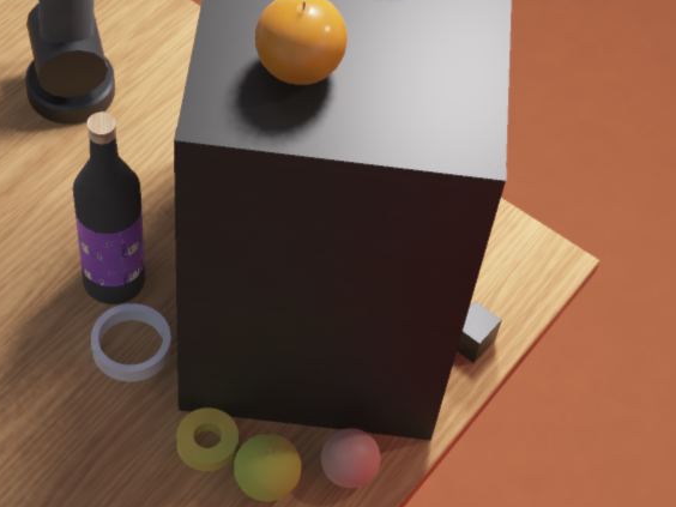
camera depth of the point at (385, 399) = 1.7 m.
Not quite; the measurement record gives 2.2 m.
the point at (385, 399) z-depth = 2.2 m.
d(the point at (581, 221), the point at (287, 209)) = 2.3 m.
